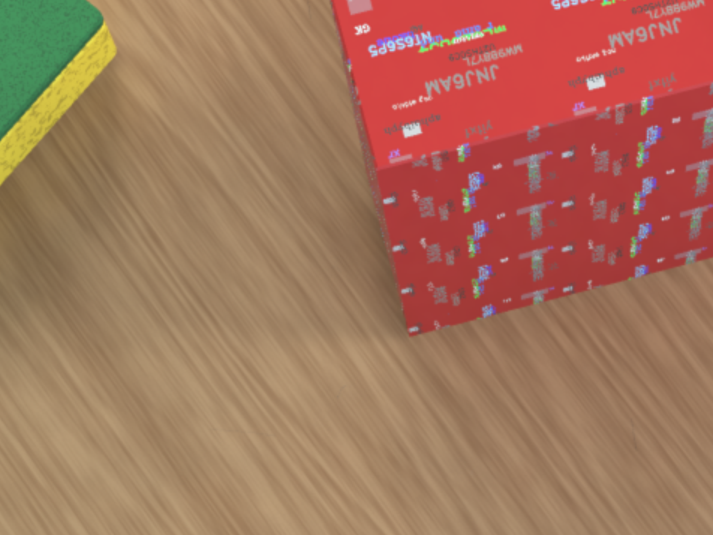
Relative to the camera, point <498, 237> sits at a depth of 102.8 cm.
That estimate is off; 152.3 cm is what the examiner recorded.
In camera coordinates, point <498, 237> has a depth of 152.3 cm.
